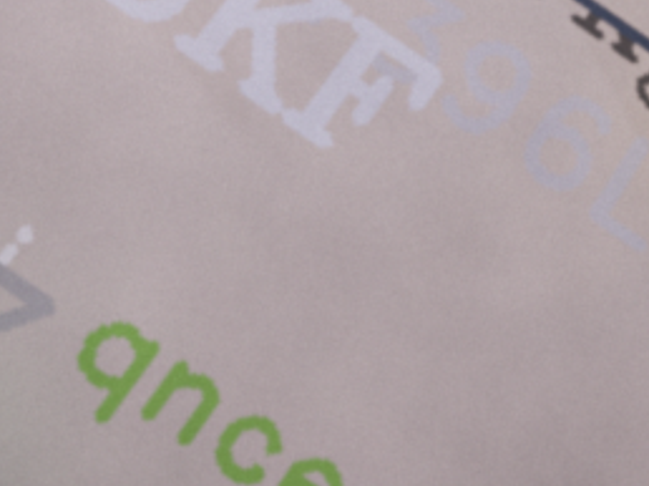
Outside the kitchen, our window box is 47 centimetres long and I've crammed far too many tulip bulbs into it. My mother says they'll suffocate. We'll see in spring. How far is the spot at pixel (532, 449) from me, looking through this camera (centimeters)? 22.1 centimetres.
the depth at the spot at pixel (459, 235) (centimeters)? 23.1 centimetres.
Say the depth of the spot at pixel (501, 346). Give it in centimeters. 22.6 centimetres.
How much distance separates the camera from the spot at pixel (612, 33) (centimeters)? 24.6 centimetres.
